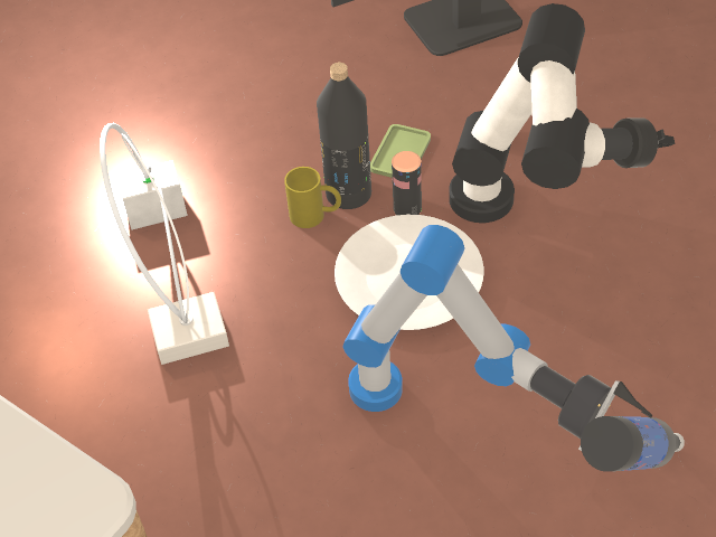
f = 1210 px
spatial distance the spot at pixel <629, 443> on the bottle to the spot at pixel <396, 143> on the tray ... 93 cm
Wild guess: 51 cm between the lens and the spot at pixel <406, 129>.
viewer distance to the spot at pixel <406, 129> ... 240 cm
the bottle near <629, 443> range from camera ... 164 cm
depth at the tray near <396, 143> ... 238 cm
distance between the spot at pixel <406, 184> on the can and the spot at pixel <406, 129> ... 25 cm
